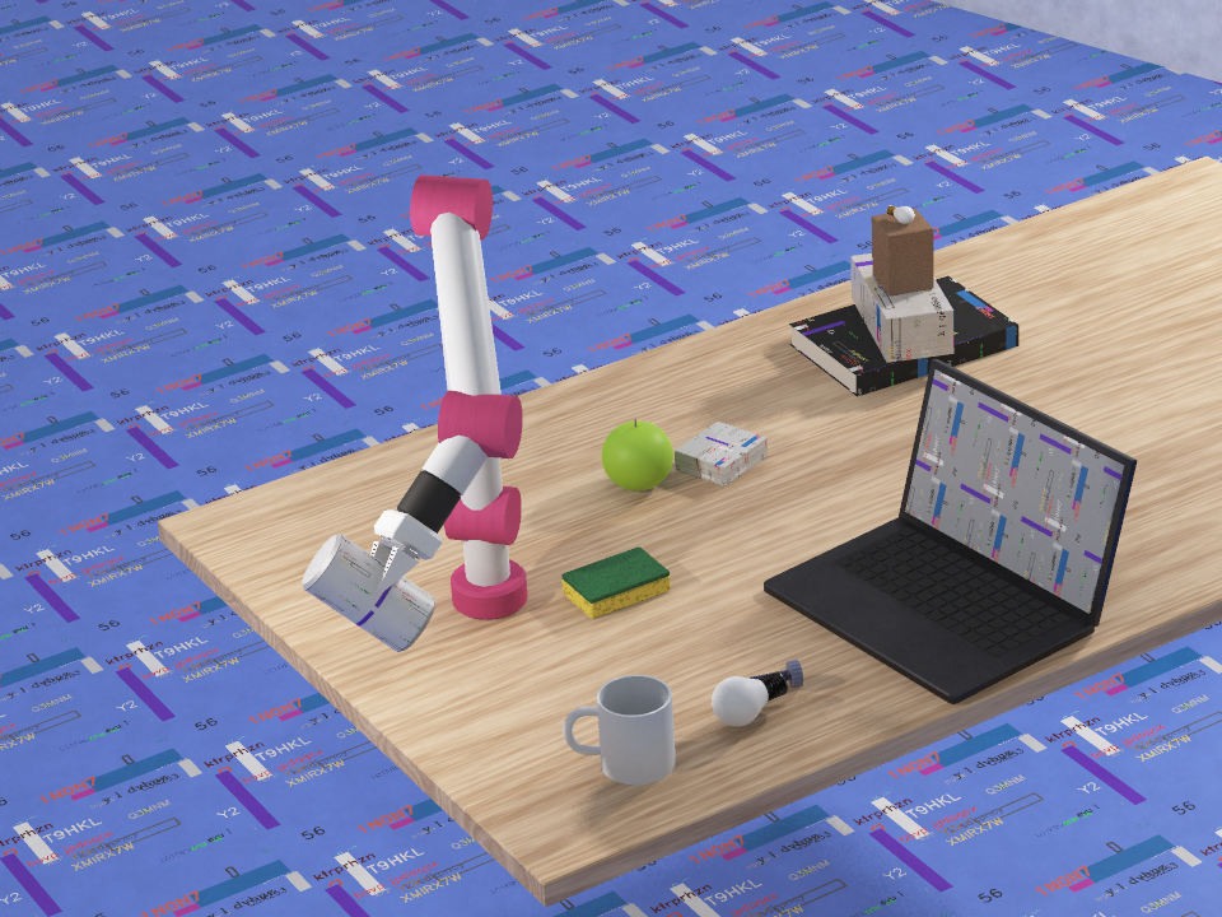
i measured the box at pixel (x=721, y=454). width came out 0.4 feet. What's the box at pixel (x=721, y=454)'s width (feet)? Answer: That's given as 0.4 feet.
